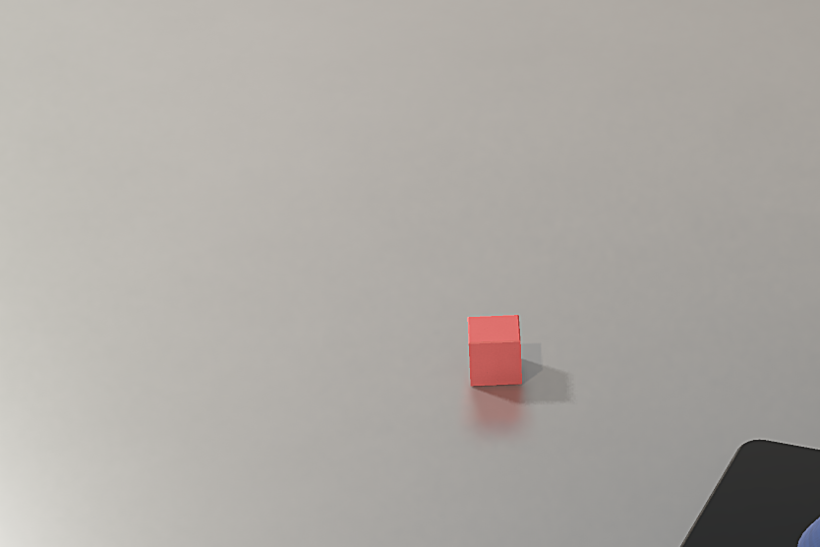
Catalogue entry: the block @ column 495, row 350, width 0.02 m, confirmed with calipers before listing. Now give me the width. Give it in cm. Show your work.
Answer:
True span = 2.0 cm (from the question)
So the width is 2.0 cm.
